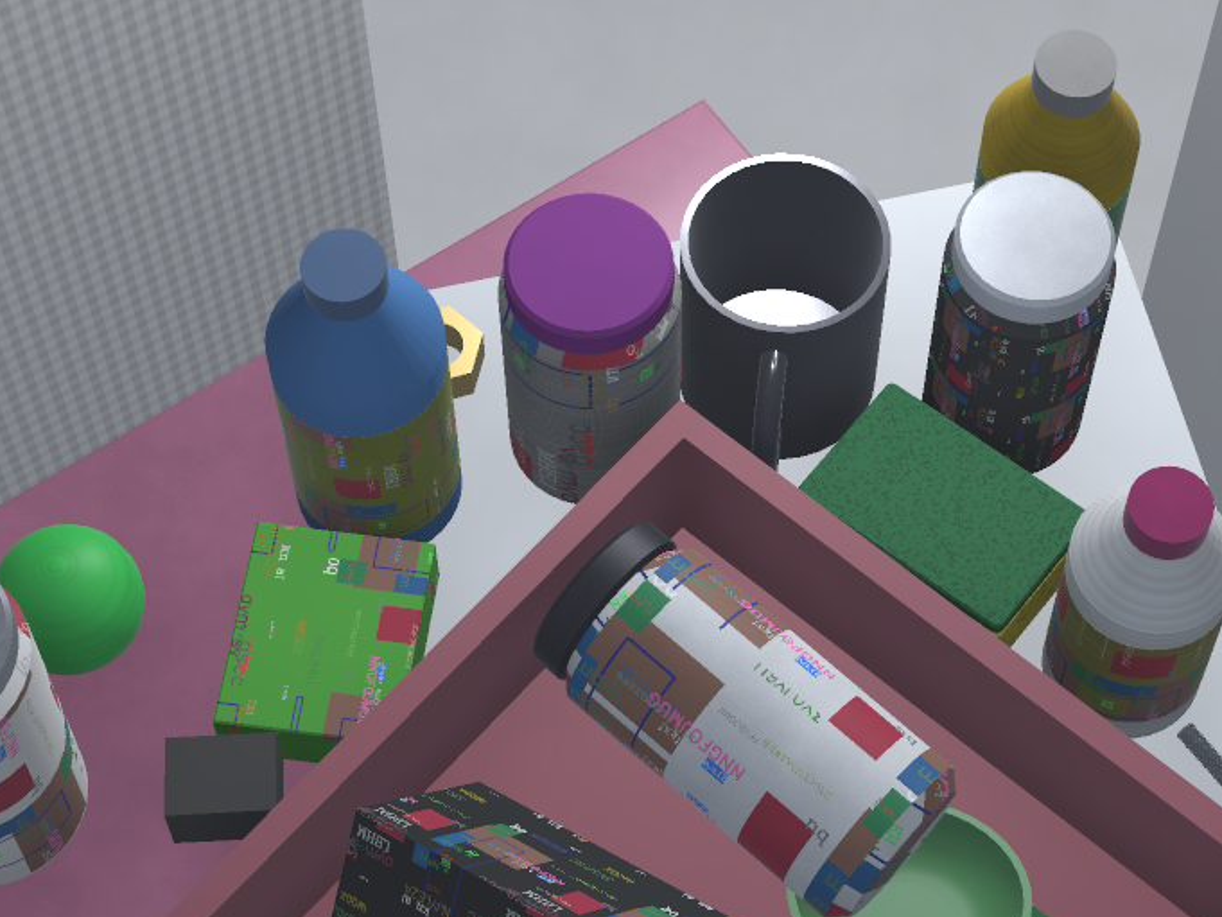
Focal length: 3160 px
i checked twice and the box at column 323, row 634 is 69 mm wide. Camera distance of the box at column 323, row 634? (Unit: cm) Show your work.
Actual size = 6.9 cm (given)
Edge pixels: (236, 624), (415, 663)
Size in the image = sqrt((415 - 236)**2 + (663 - 624)**2) = 183 px
Depth = focal length * actual size / size in the image = 3160 * 6.9 / 183 = 119.1 cm
